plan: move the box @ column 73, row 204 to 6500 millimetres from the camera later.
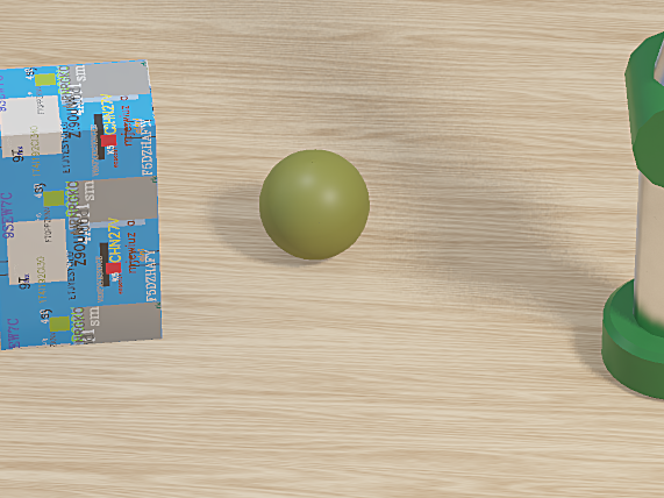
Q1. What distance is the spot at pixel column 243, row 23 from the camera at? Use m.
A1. Close to 3.33 metres.

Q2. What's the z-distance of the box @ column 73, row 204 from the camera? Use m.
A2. Close to 3.01 metres.

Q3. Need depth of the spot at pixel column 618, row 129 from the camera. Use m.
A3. It's roughly 3.24 metres from the lens.

